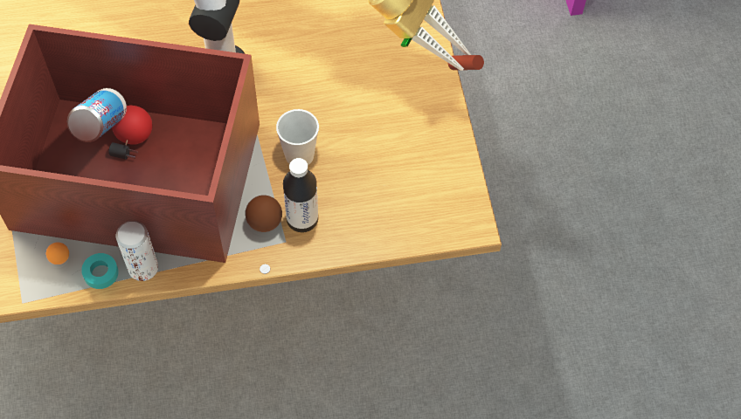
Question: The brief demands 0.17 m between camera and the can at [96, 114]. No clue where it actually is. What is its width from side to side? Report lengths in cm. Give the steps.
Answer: Depth ≈ 202.3 cm
Endpoints: (85, 100), (108, 129)
Apparent size = √((108 - 85)² + (129 - 100)²) = 37 px
Focal length ≈ 1160 px
Actual size = depth × apparent size / focal length = 202.3 × 37 / 1160 = 6.5 cm
